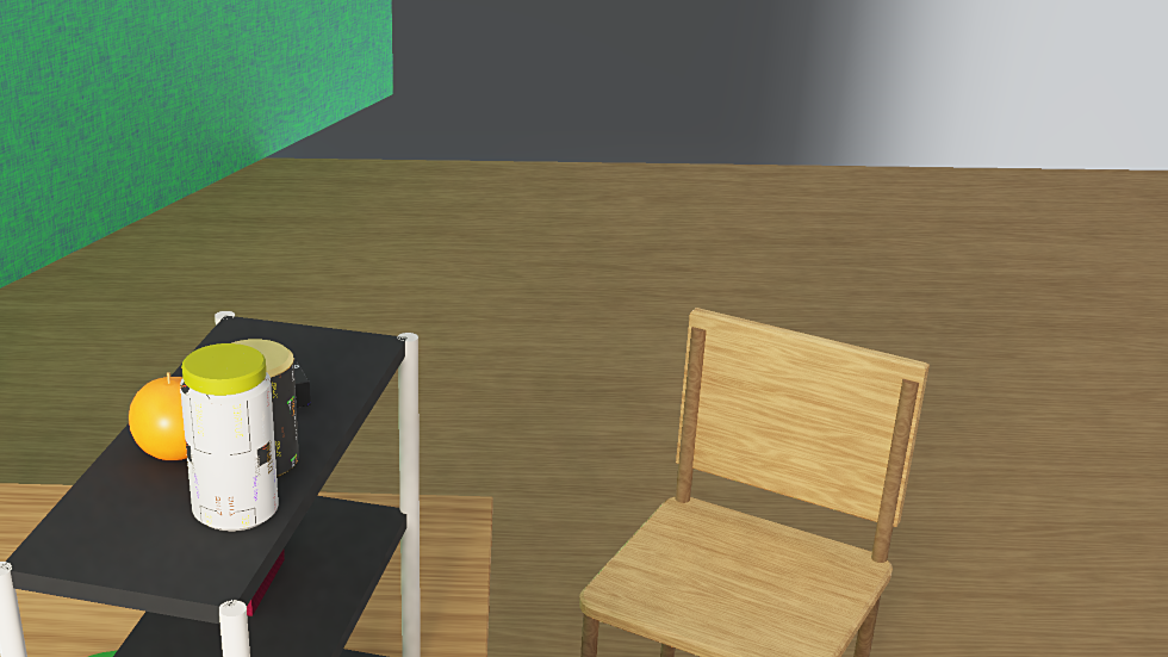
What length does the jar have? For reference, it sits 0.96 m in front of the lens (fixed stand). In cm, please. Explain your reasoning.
Depth = 96.0 cm (as stated)
Edges: (221, 343), (238, 530)
Size in pixels = sqrt((238 - 221)**2 + (530 - 343)**2) = 188 px
Focal length ~ 1560 px
Physical size = depth * size in pixels / focal length = 96.0 * 188 / 1560 = 11.6 cm
